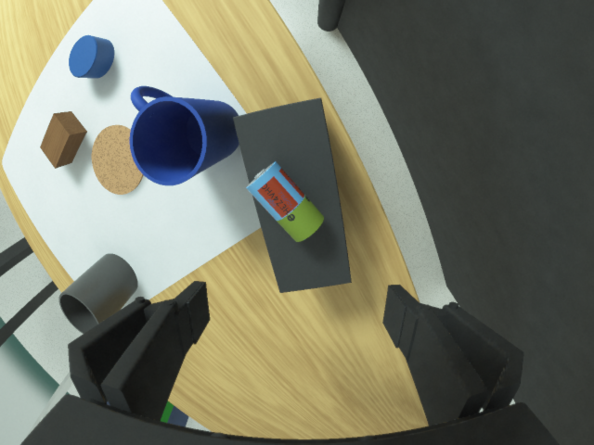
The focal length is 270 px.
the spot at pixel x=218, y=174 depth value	285 millimeters
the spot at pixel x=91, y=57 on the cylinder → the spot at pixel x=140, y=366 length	318 millimeters
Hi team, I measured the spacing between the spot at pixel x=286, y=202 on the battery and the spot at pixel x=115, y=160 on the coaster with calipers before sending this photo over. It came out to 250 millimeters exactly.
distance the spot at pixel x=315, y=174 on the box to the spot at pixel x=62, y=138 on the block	312 millimeters
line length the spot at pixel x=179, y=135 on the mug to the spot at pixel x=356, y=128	976 millimeters
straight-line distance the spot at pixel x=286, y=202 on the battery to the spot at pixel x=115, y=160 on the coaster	250 millimeters
